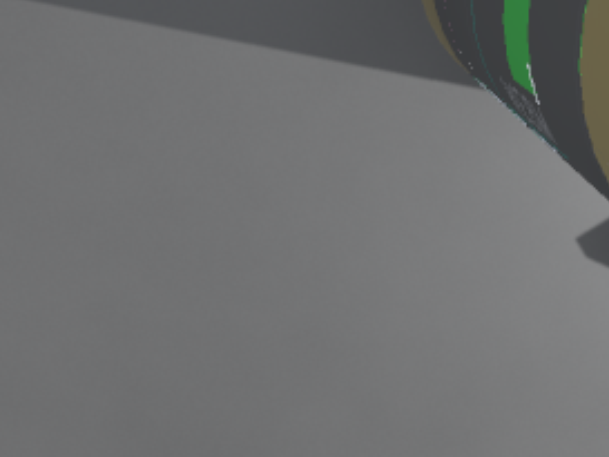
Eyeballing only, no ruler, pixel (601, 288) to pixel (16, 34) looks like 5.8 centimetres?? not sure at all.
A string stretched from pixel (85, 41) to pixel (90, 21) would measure 0.4 centimetres.
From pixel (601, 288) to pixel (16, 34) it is 12.1 centimetres.
